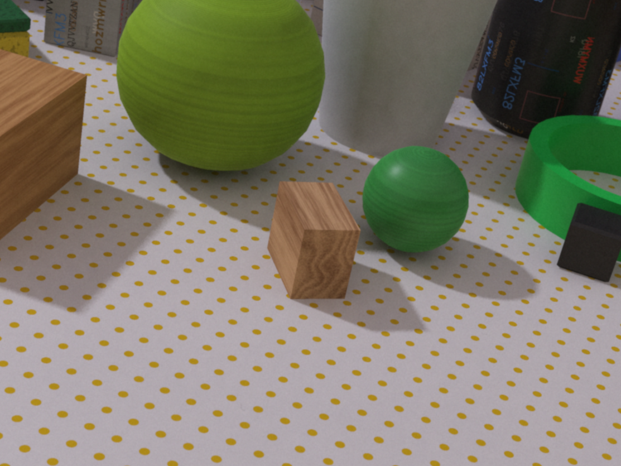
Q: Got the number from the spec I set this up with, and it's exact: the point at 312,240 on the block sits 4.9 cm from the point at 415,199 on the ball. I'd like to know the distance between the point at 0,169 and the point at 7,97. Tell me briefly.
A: Straight line: 3.2 cm.
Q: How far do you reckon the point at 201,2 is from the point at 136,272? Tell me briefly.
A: Straight line: 10.6 cm.
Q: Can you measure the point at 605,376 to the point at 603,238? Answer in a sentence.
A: It comes to 6.8 cm.
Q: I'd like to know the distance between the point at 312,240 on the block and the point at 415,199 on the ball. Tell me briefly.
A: Using the given value, 4.9 cm.
